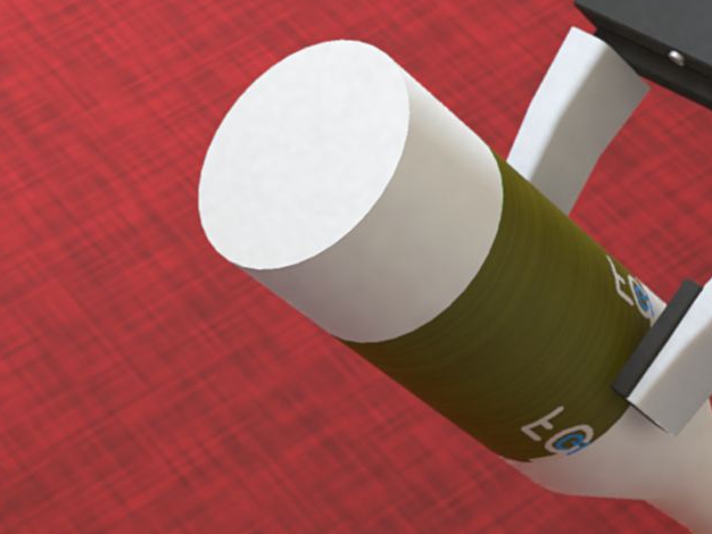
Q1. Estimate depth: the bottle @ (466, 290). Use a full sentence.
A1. In camera coordinates, the bottle @ (466, 290) has a depth of 22.1 in.

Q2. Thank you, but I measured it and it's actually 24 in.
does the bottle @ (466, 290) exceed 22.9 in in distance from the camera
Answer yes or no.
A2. Yes

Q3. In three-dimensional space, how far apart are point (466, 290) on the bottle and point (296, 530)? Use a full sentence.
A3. A straight line from point (466, 290) on the bottle to point (296, 530) would be 8.3 in long.

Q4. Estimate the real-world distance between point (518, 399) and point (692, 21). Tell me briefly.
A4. Straight-line distance, point (518, 399) to point (692, 21): 5.2 in.

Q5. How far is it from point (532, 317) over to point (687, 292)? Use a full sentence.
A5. The 3D distance between point (532, 317) and point (687, 292) comes to 2.1 in.

